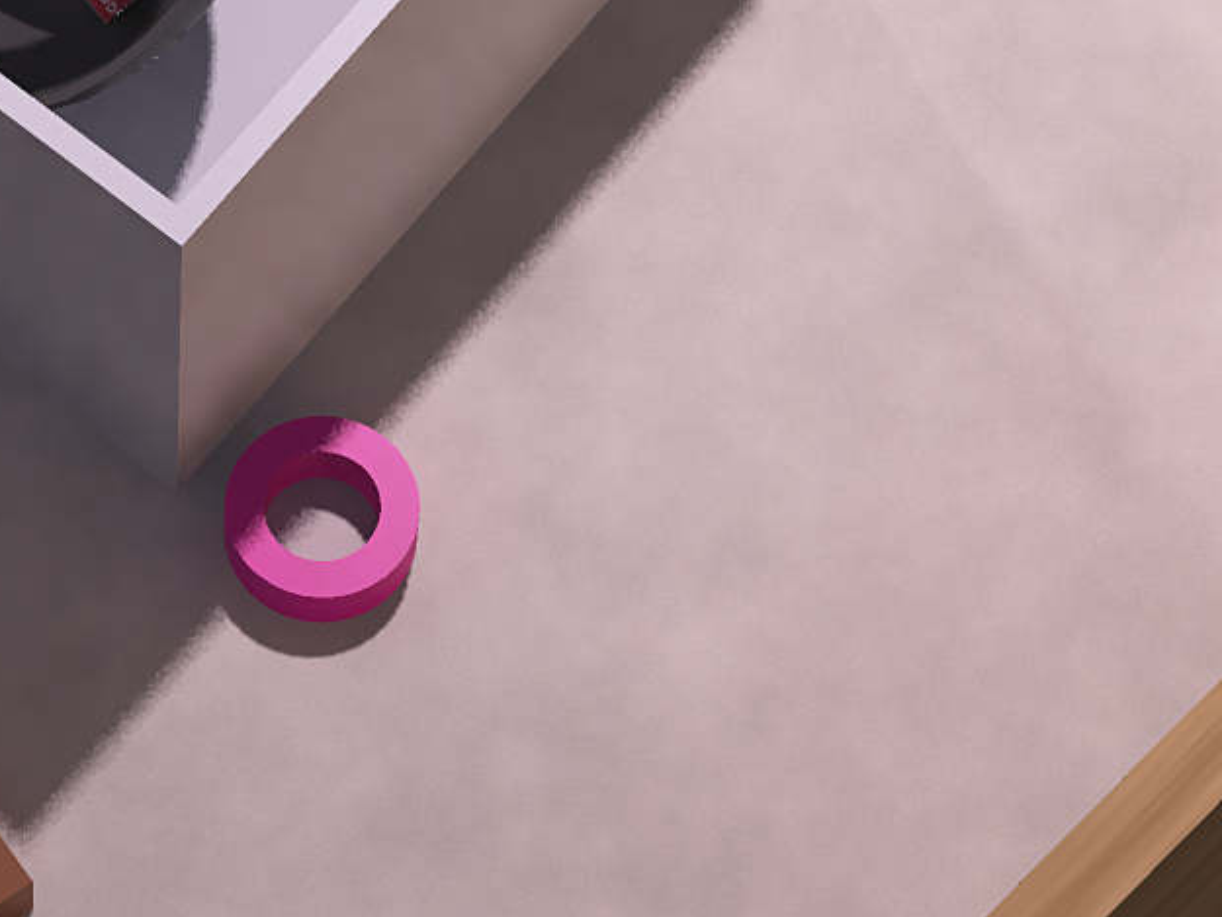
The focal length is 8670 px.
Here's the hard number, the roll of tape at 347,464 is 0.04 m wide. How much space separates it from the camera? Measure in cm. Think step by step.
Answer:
True size ~ 4.0 cm, as given
Endpoints: (225, 519), (417, 519)
Apparent size = 417 - 225 = 192 px
Distance = focal length * true size / apparent size = 8670 * 4.0 / 192 = 180.6 cm
